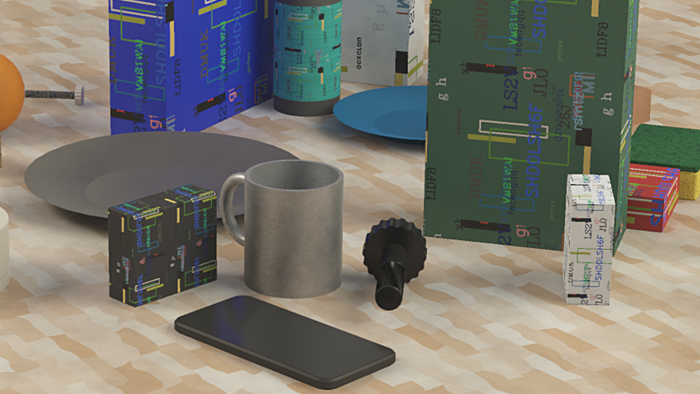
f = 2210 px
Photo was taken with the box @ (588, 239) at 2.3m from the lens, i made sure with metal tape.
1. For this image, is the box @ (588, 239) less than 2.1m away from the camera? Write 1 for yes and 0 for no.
0
